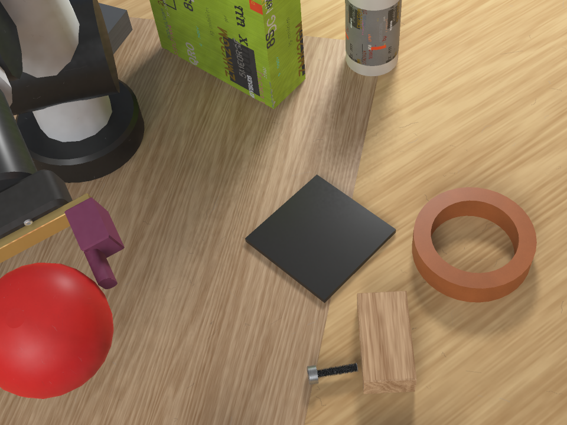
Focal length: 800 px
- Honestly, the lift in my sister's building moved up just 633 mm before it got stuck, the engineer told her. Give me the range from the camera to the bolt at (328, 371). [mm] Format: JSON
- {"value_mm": 646}
